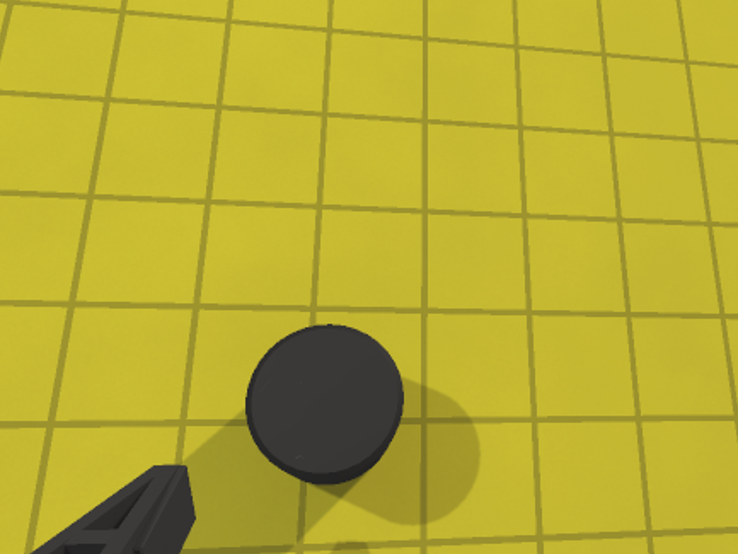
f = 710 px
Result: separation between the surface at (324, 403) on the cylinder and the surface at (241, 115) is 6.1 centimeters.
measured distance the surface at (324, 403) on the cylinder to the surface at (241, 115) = 6.1 centimeters.
